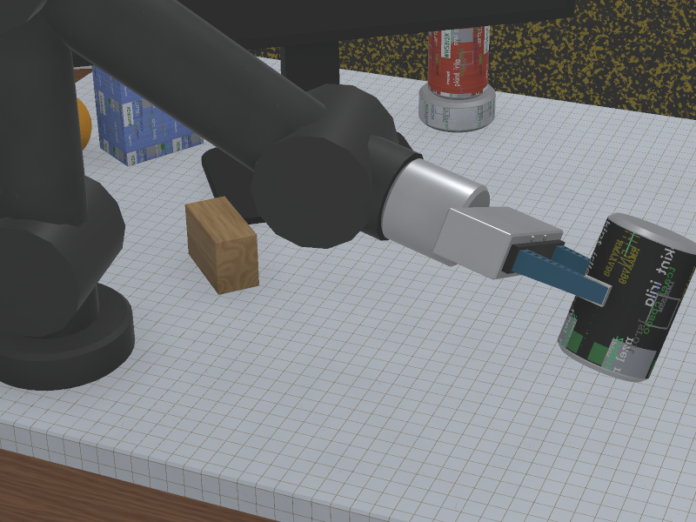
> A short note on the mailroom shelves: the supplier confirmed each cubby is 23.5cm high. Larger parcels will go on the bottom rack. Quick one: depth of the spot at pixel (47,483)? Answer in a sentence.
The spot at pixel (47,483) is at a depth of 239.2cm.
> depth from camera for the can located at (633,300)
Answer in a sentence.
The distance between the lens and the can located at (633,300) is 110cm.
